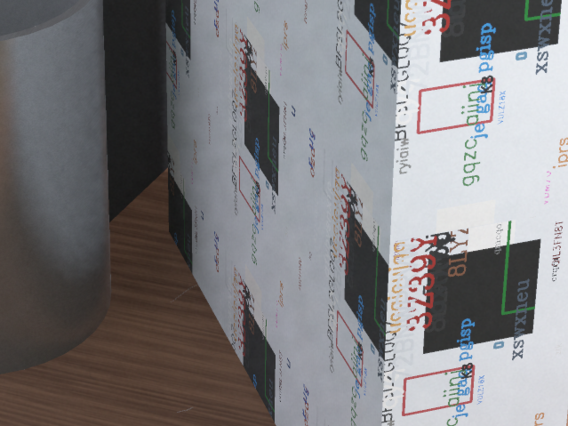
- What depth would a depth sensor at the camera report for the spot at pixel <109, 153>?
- About 0.748 meters.
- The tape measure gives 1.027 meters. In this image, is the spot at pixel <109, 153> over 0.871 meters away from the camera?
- Yes.
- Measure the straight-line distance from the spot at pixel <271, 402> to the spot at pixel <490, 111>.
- About 0.226 meters.
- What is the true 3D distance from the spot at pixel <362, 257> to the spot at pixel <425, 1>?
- About 0.111 meters.
